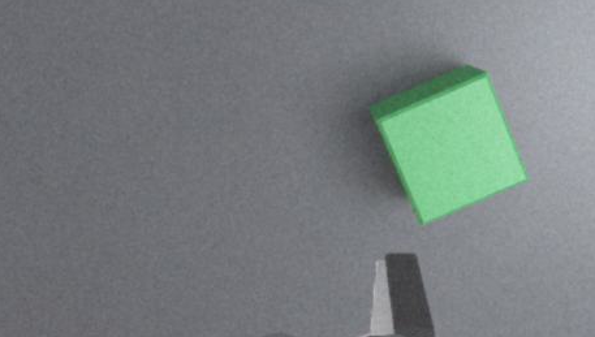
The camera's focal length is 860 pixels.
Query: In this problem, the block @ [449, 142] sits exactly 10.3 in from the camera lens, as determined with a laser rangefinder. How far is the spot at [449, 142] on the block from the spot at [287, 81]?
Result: Approx. 2.5 in
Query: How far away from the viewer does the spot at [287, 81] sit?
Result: Approx. 11.6 in
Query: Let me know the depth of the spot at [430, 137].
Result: Approx. 10.3 in
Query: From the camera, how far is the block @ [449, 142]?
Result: 10.3 in
